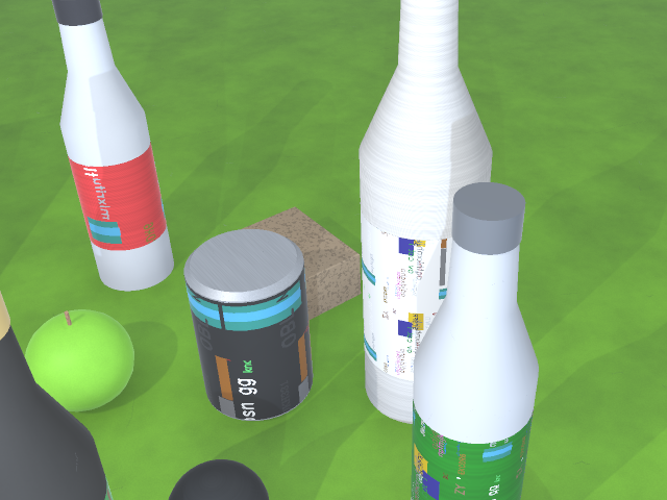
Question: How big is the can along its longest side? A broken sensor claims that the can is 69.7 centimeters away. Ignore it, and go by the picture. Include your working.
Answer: Depth: about 53.8 cm
Endpoints: (241, 229), (256, 420)
Span in pixels = sqrt((256 - 241)^2 + (420 - 229)^2) = 192 px
Focal length: about 830 px
Physical span = depth * span in pixels / focal length = 53.8 * 192 / 830 = 12.4 cm
